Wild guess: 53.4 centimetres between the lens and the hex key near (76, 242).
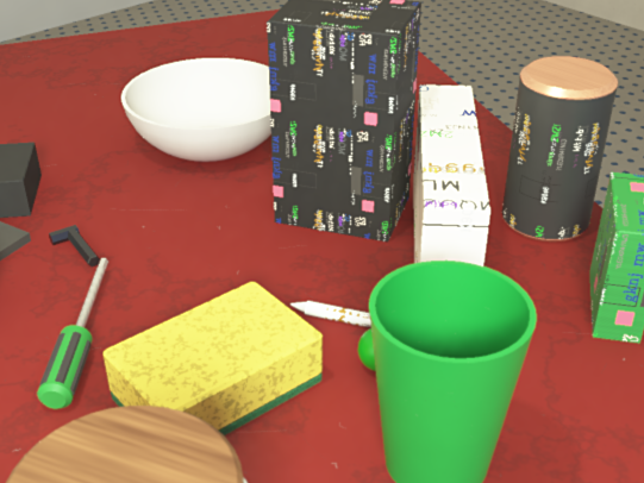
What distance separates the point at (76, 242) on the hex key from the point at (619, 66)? About 242.8 centimetres.
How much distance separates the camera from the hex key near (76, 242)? I'd say 66.1 centimetres.
